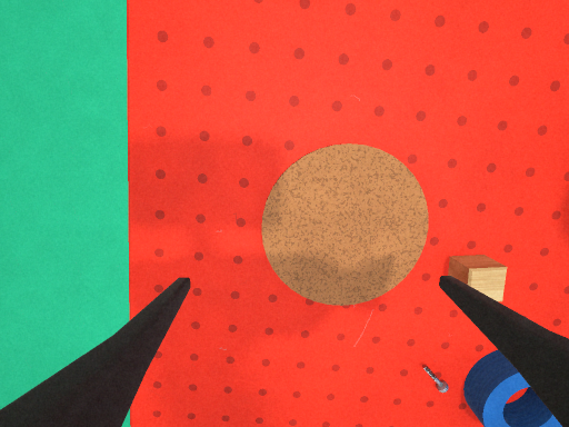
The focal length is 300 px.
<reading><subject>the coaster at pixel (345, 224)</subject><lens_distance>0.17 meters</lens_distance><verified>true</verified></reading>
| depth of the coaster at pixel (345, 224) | 0.17 meters. |
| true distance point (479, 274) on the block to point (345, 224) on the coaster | 0.076 meters. |
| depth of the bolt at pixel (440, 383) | 0.195 meters. |
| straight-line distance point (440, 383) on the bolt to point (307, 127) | 0.185 meters. |
